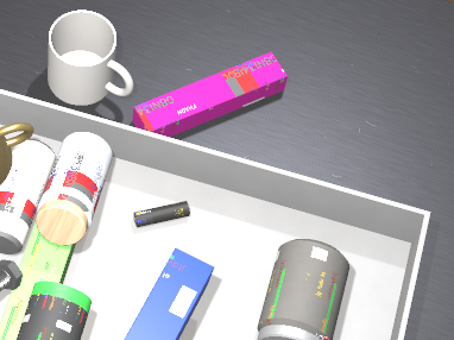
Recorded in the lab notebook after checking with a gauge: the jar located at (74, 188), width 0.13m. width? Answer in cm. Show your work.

True span = 13.0 cm (your figure)
There's nothing to calculate: the width is 13.0 cm.
